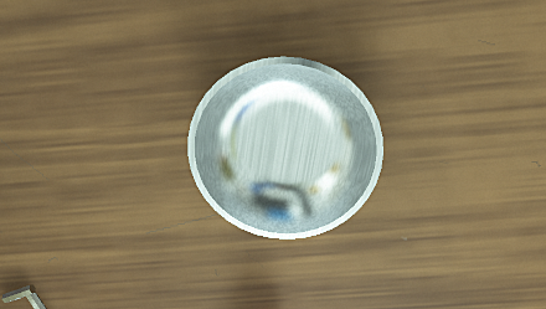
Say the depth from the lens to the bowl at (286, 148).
I'd say 0.283 m.

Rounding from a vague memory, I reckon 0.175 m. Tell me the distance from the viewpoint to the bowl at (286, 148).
Looks like 0.283 m.

